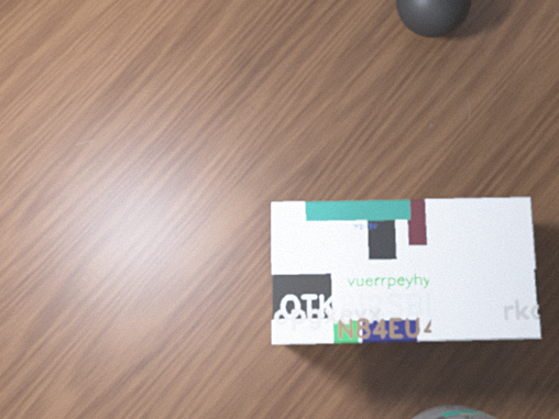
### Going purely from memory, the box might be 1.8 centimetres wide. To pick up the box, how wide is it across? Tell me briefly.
The box: about 6.5 centimetres.

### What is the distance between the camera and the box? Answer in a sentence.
The camera is 37.3 centimetres from the box.

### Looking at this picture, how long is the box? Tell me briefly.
12.2 centimetres.

